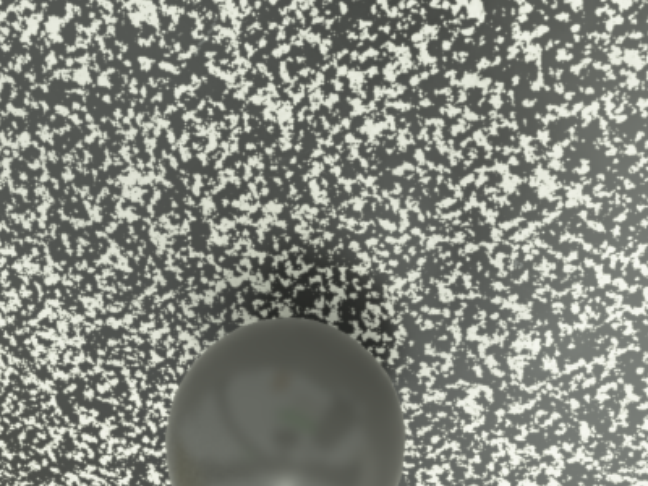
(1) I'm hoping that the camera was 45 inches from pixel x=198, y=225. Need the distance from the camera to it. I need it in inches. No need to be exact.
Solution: 6
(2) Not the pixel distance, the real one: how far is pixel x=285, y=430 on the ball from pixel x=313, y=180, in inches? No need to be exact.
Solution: 2
